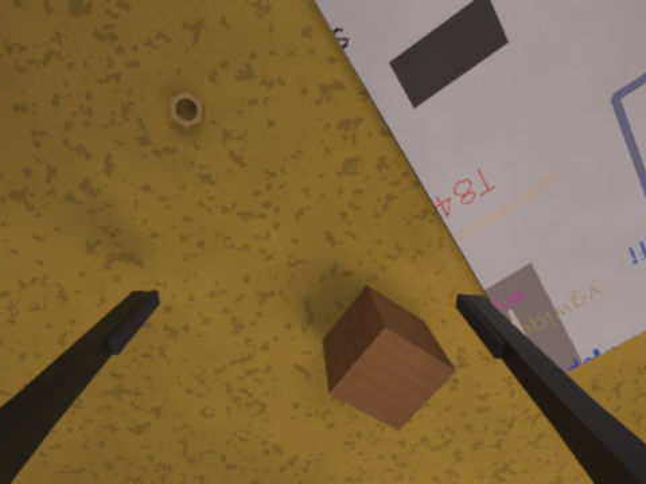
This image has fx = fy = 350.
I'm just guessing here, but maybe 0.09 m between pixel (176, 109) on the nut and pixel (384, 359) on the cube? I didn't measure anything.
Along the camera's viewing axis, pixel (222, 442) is 0.16 m out.
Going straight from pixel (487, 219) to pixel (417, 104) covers 0.05 m.
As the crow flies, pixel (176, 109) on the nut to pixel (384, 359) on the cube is 0.11 m.
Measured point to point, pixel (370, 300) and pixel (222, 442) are 0.1 m apart.
